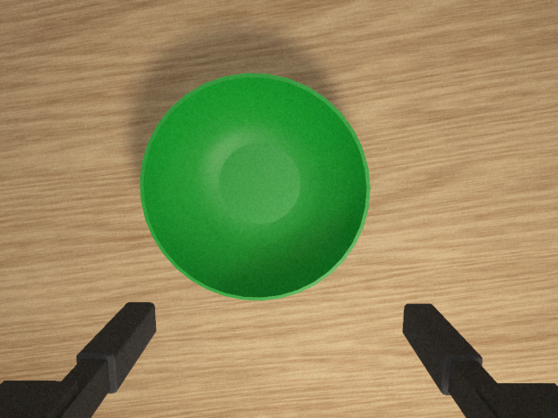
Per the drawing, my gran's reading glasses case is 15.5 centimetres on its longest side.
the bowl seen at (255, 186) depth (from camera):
34.9 centimetres
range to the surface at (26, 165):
35.4 centimetres
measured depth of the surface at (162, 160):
30.7 centimetres
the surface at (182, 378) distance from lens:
40.1 centimetres
